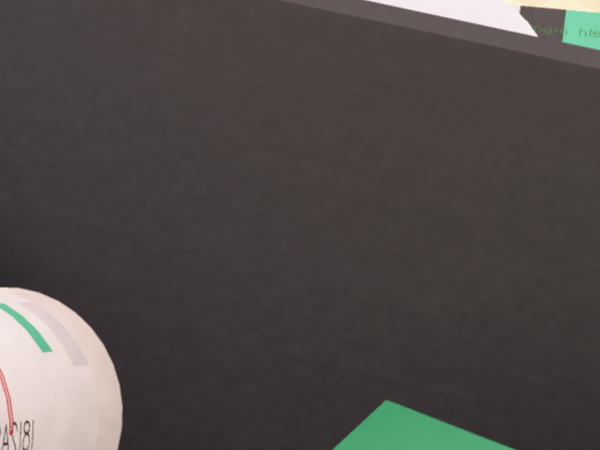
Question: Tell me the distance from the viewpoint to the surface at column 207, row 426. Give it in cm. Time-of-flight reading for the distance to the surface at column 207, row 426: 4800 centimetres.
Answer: I think there's been a mix-up: it looks like 83.2 centimetres, not 4800 centimetres.

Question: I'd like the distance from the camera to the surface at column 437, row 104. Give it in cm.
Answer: Approx. 74.4 centimetres

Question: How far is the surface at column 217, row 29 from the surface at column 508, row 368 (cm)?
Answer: Approx. 10.7 centimetres

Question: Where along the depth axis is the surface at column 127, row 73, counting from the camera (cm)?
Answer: Approx. 76.8 centimetres

